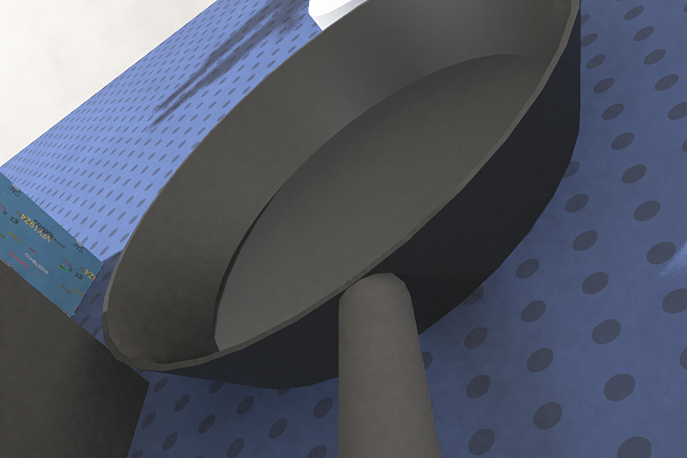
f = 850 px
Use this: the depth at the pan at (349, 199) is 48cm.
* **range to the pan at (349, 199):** 48cm
